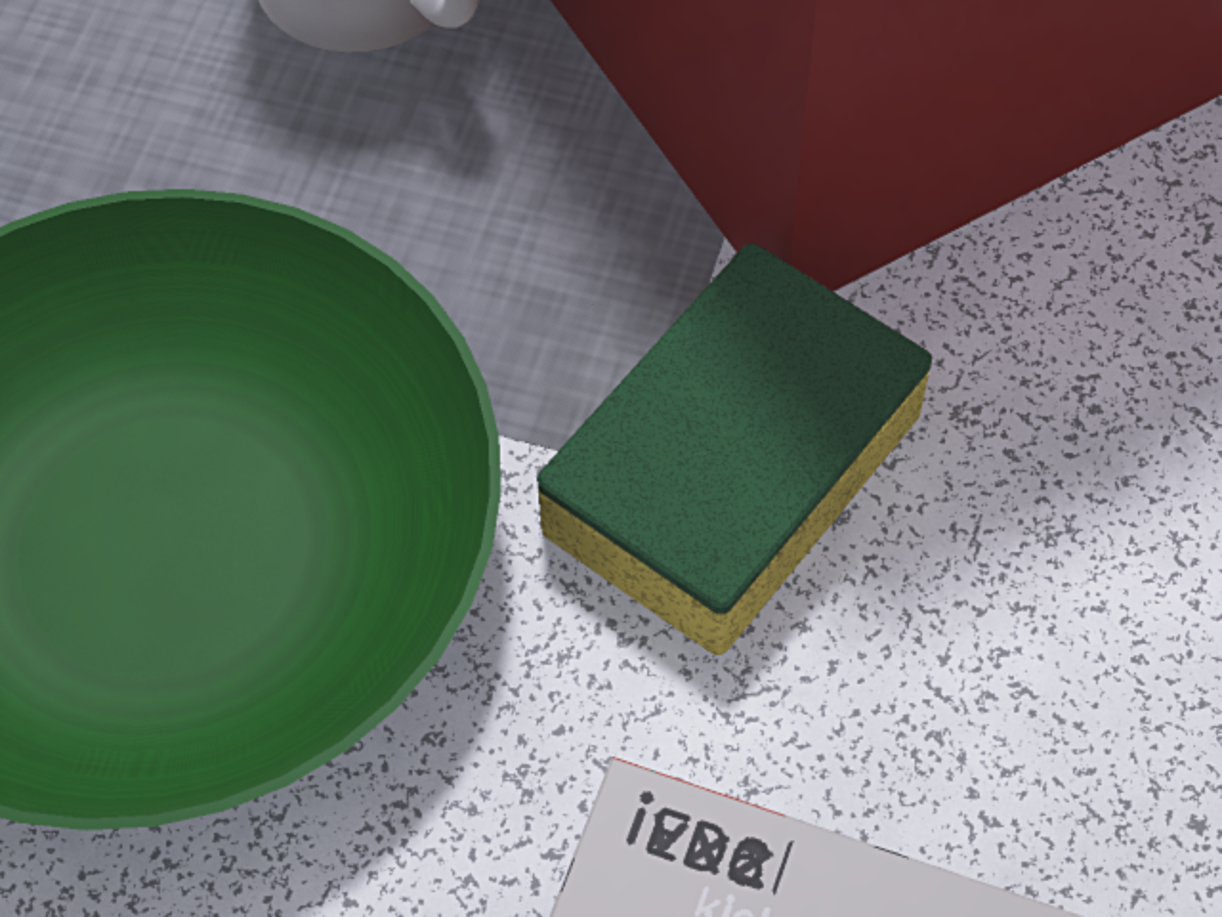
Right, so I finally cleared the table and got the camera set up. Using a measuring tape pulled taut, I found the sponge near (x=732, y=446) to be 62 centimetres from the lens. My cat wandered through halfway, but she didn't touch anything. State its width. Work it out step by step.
Depth ≈ 62.0 cm (from the question)
Edges: (639, 363), (832, 522)
Span in pixels = √((832 - 639)² + (522 - 363)²) = 250 px
Focal length ≈ 2250 px
Physical span = depth × span in pixels / focal length = 62.0 × 250 / 2250 = 6.9 cm
